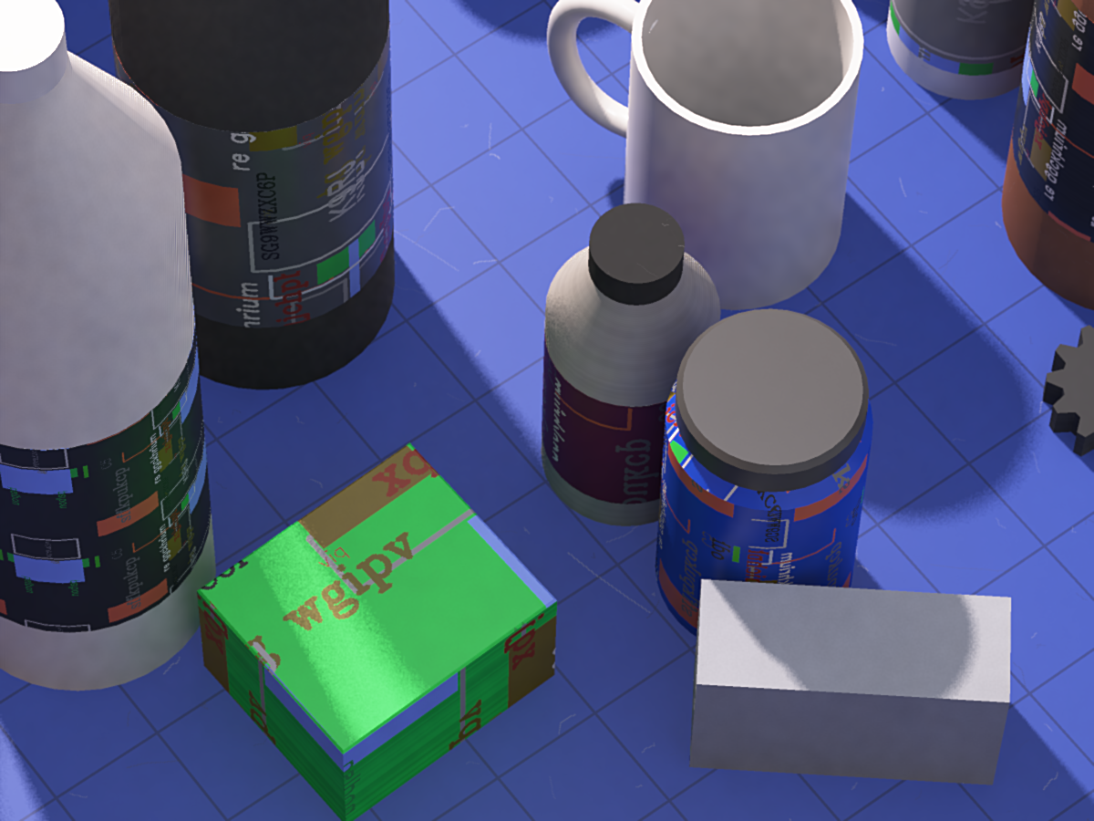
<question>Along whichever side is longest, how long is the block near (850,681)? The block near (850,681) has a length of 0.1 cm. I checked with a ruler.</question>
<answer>Roughly 0.1 m. The 0.1 cm figure must have the wrong number or unit.</answer>
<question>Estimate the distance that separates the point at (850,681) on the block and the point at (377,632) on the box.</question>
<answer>0.15 m</answer>
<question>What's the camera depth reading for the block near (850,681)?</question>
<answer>1.55 m</answer>
